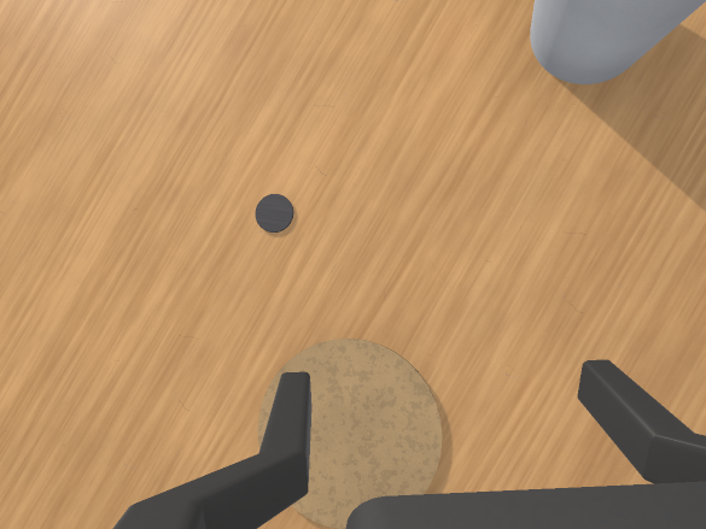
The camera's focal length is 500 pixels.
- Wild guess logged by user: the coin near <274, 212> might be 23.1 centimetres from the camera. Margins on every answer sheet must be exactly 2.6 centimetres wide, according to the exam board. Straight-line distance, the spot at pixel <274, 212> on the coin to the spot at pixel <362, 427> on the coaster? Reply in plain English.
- The spot at pixel <274, 212> on the coin and the spot at pixel <362, 427> on the coaster are 13.4 centimetres apart.
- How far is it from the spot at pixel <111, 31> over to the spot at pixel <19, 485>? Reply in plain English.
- As the crow flies, the spot at pixel <111, 31> to the spot at pixel <19, 485> is 29.7 centimetres.
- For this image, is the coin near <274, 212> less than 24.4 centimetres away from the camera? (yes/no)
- No.
